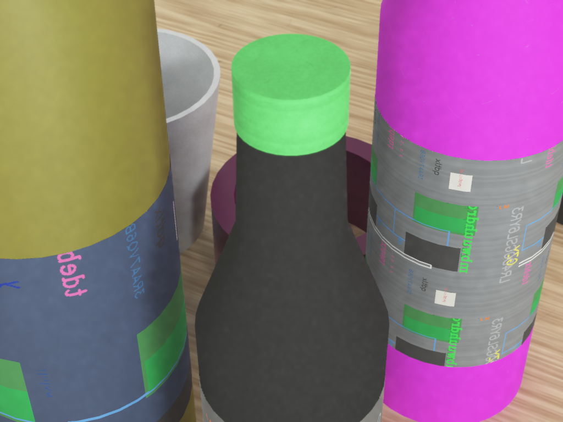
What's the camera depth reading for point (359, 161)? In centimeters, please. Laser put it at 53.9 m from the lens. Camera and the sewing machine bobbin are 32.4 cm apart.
About 53.9 cm, going by the photo. Is 53.9 m a typo?
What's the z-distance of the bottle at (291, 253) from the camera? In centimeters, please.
28.7 cm
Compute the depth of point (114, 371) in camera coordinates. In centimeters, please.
37.2 cm
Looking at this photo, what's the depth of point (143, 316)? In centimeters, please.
36.7 cm
